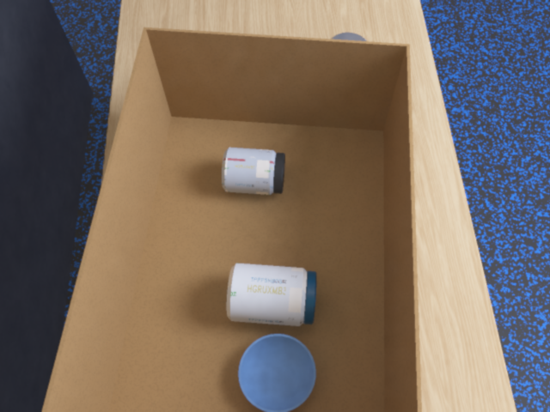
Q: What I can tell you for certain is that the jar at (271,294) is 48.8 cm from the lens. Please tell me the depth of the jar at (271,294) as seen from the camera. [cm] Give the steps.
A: Depth ≈ 48.8 cm (your figure)
So the depth is 48.8 cm.
